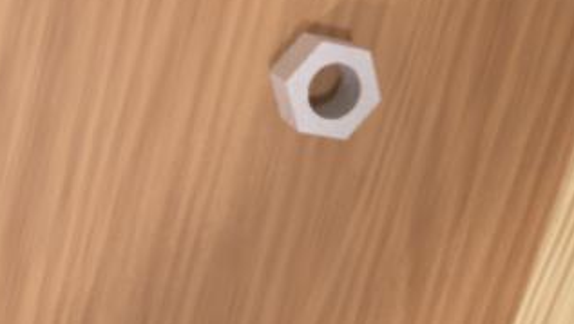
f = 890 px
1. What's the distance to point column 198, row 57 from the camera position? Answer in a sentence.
Seen from the camera, point column 198, row 57 lies at a depth of 36.1 centimeters.
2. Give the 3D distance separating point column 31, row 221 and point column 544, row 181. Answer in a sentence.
The vector from point column 31, row 221 to point column 544, row 181 has a length of 24.8 centimeters.
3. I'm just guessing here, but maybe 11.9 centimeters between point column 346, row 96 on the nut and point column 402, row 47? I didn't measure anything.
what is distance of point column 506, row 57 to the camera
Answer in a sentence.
The distance from the camera to point column 506, row 57 is 41.5 centimeters.
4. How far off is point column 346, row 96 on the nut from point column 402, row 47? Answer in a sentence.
The vector from point column 346, row 96 on the nut to point column 402, row 47 has a length of 3.7 centimeters.
